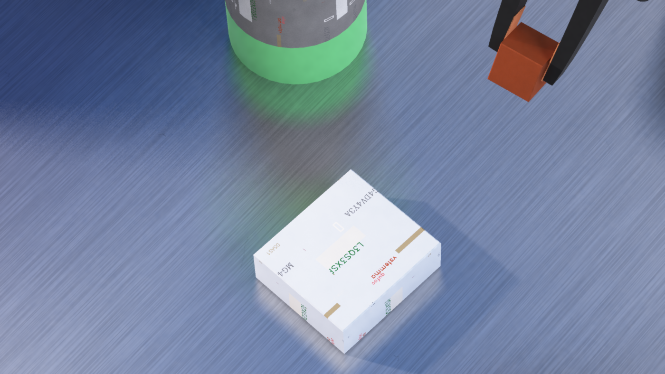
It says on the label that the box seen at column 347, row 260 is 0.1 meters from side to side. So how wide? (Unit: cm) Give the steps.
Real size = 10.0 cm (as stated)
Answer: 10.0 cm
